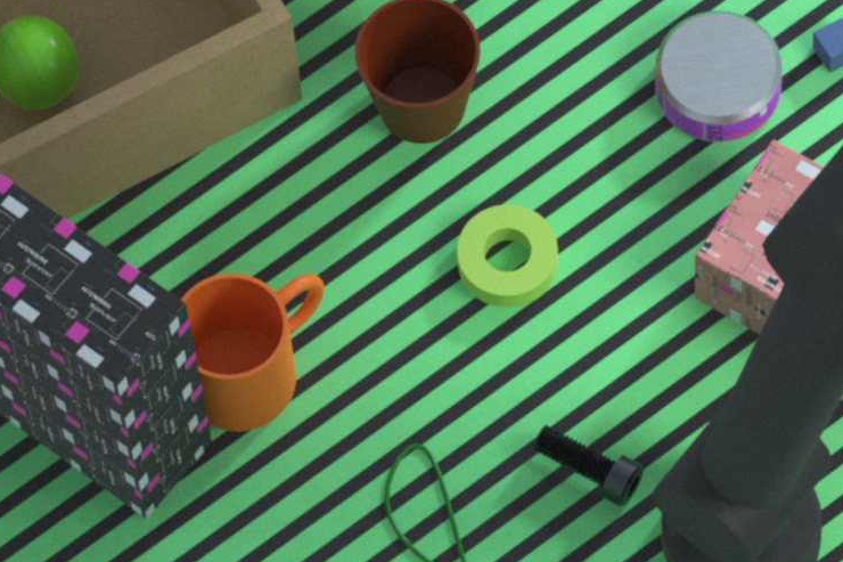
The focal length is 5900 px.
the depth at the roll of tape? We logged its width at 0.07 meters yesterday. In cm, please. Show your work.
Real span = 7.0 cm (given)
Opposite edges: (458, 256), (557, 256)
Span in pixels = 557 − 458 = 99 px
Distance = focal length × real span / span in pixels = 5900 × 7.0 / 99 = 417.2 cm
